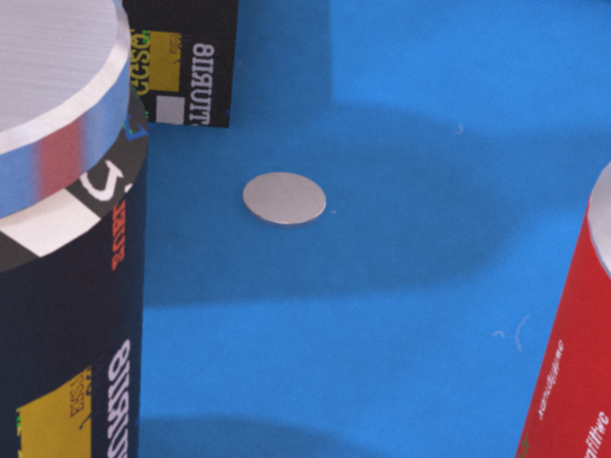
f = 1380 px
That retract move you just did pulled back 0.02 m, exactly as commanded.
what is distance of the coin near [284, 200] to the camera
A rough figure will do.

roughly 0.4 m

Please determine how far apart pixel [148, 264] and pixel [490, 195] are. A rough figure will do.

roughly 0.11 m

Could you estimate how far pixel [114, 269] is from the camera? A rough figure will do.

roughly 0.22 m

